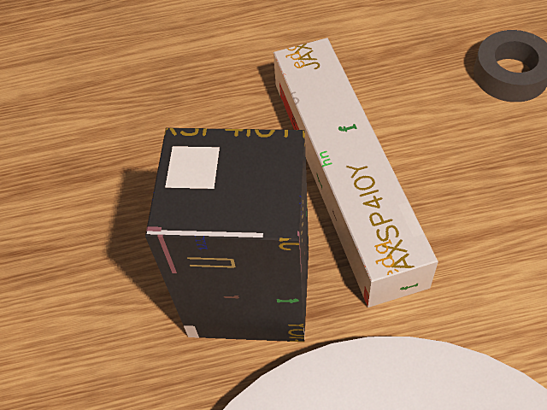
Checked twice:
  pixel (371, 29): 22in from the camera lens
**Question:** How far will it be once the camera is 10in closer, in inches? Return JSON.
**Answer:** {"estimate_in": 12}

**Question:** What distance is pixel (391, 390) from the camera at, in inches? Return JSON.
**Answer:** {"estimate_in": 15.4}

